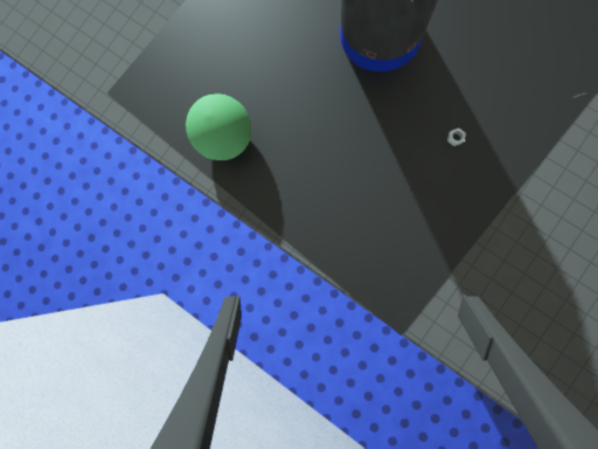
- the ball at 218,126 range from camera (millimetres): 227
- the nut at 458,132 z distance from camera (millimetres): 252
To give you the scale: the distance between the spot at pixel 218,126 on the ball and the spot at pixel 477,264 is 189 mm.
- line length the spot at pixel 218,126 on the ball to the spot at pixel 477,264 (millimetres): 189
